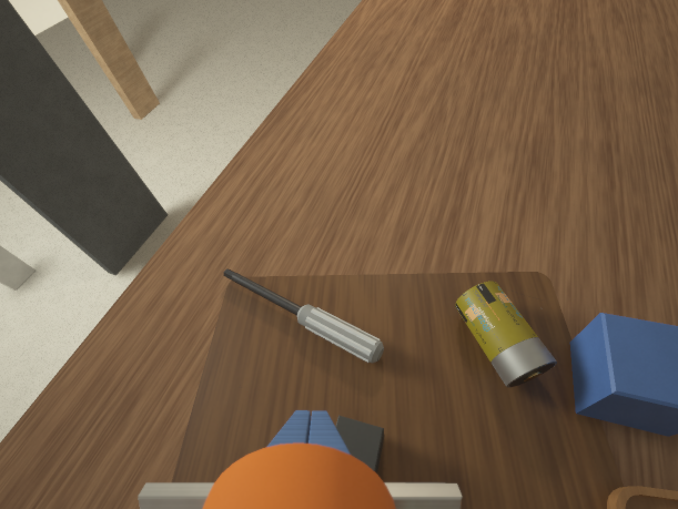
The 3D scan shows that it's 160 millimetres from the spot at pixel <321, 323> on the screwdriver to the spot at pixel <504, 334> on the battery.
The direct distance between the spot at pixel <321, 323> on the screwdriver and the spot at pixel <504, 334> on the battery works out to 160 millimetres.
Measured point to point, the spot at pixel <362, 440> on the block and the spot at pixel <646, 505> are 199 millimetres apart.
